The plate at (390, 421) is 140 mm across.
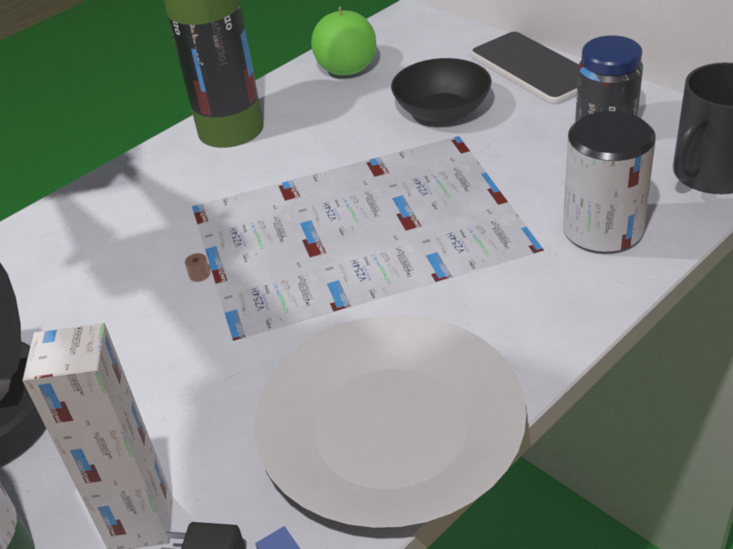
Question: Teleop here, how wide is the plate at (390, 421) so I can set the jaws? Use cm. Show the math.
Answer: True size = 14.0 cm (your figure)
So the width is 14.0 cm.
